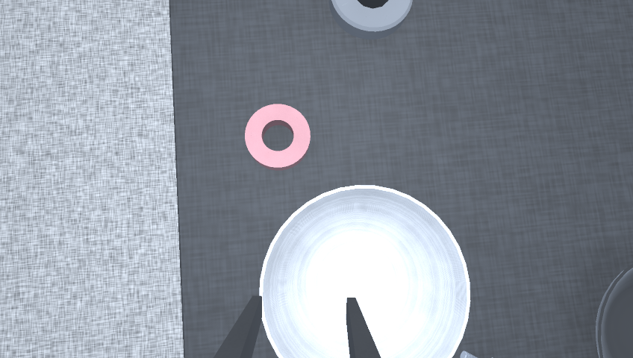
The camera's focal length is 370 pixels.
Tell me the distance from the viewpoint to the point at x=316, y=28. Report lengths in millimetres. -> 410
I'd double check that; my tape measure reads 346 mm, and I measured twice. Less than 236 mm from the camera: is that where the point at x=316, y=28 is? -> no
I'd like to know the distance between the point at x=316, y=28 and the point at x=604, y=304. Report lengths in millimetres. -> 333
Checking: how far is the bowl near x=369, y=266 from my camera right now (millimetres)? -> 316
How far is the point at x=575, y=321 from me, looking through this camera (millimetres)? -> 323
